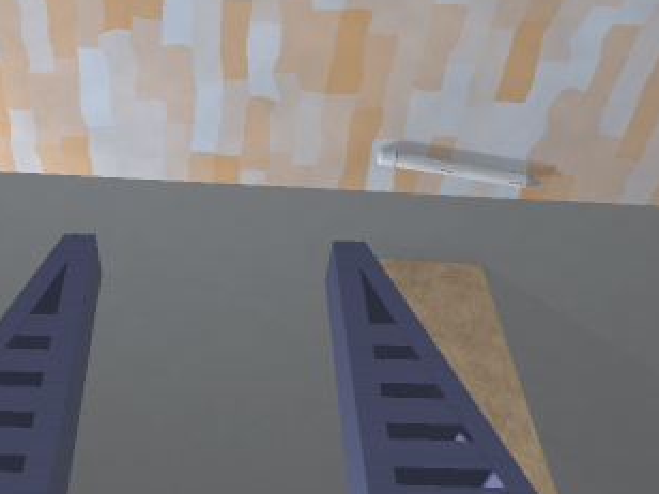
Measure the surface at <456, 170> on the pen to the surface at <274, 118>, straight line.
~133 mm
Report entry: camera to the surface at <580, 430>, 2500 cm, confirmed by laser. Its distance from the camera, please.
Roughly 2537 mm. The 2500 cm figure must have the wrong number or unit.
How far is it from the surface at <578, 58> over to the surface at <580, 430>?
~2229 mm
